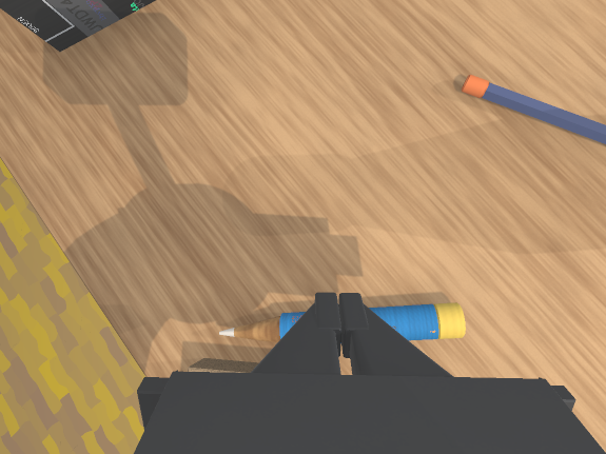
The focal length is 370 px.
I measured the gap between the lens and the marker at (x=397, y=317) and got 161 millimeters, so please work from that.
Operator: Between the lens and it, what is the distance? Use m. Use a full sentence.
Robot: The marker at (x=397, y=317) is at a depth of 0.161 meters.
